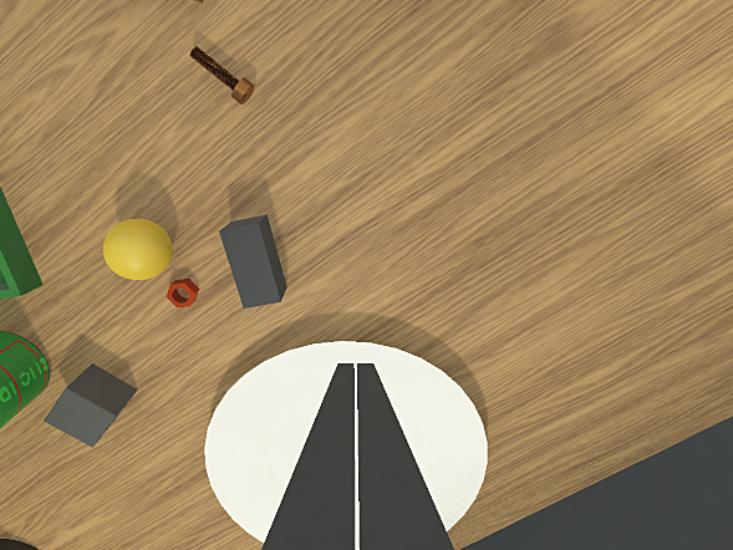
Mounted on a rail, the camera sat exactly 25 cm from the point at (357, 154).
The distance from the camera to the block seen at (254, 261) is 24.7 cm.
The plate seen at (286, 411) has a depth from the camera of 31.1 cm.
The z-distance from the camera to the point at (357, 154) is 25 cm.
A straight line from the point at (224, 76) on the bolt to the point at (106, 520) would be 37.1 cm long.
